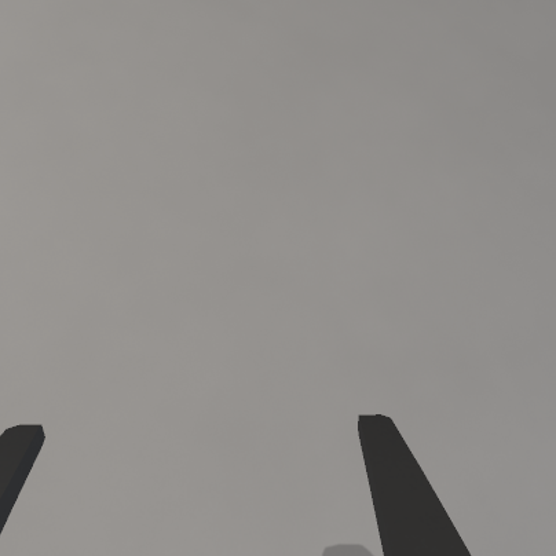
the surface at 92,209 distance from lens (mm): 203
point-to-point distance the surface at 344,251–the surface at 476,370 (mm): 70
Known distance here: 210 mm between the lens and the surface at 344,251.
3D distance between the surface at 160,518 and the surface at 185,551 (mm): 13
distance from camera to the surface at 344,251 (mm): 210
